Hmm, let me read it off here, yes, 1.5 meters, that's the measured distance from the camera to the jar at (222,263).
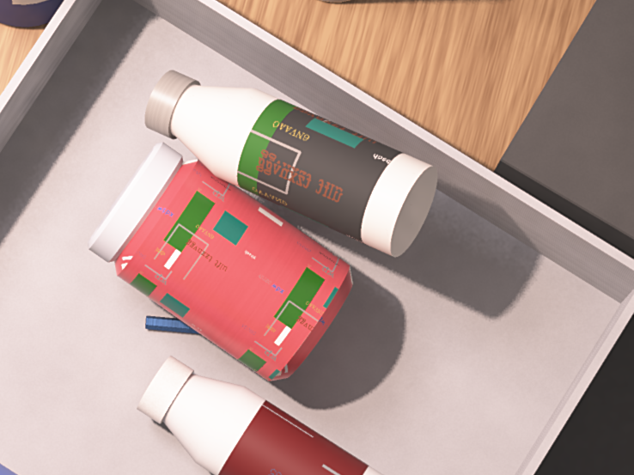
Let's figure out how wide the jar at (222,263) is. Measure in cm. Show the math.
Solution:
Depth ≈ 150.0 cm (your figure)
Opposite edges: (182, 321), (262, 204)
Span in the image = √((262 - 182)² + (321 - 204)²) = 142 px
Focal length ≈ 3310 px
Real span = depth · span in the image / focal length = 150.0 · 142 / 3310 = 6.4 cm
